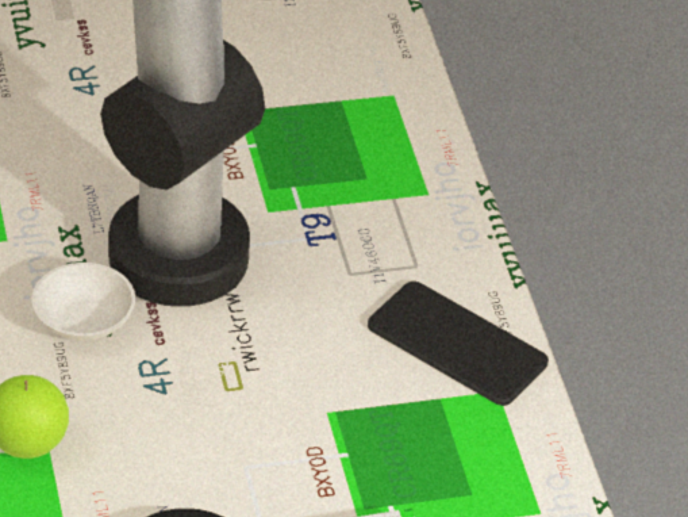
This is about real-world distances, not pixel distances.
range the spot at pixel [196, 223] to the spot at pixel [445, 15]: 145 centimeters.
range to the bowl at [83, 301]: 244 centimeters.
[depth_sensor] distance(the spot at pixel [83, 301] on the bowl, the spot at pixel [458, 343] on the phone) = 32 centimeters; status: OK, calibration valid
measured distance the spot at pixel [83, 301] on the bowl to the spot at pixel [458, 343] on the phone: 32 centimeters.
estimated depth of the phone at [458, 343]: 241 centimeters.
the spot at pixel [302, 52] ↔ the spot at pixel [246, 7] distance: 8 centimeters.
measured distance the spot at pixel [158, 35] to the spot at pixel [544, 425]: 45 centimeters.
